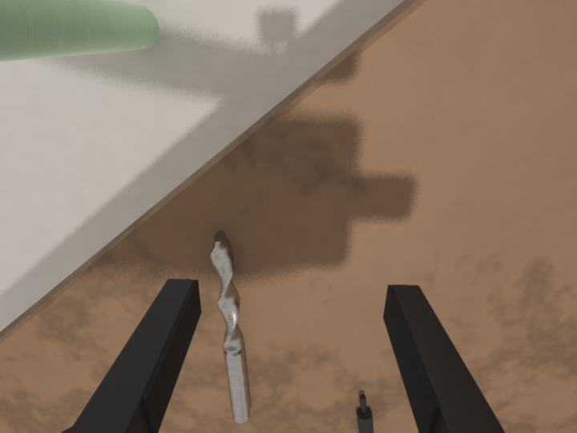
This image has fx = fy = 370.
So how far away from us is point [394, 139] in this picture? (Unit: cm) Around 14.7 centimetres.
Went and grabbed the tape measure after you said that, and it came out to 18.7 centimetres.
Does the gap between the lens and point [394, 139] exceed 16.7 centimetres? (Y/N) Y
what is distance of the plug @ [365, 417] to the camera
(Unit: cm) 26.7 centimetres from the camera.
